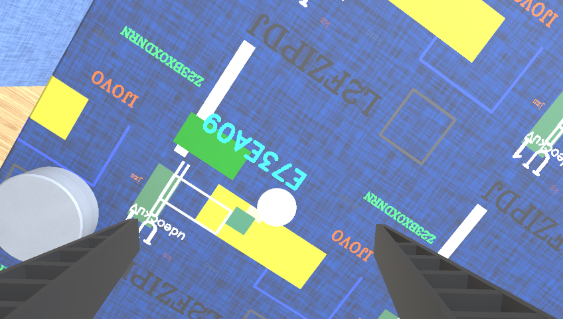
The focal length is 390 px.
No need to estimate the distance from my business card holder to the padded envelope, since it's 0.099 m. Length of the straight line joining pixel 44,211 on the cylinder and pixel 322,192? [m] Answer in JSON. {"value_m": 0.171}
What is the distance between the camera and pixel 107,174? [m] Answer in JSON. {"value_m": 0.255}
